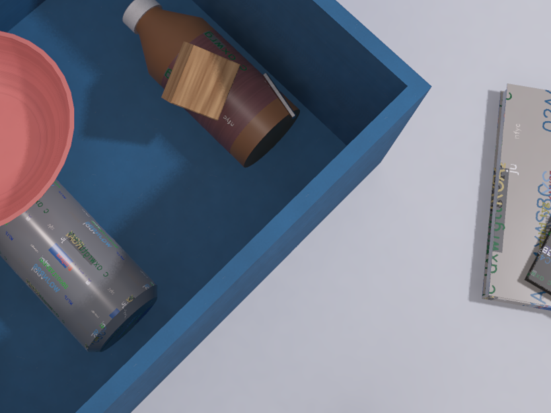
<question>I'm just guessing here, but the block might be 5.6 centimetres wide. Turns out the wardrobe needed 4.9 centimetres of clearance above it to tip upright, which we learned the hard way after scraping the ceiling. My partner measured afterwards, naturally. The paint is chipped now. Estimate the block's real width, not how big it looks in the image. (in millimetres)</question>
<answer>42 millimetres</answer>
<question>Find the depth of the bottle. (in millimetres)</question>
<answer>571 millimetres</answer>
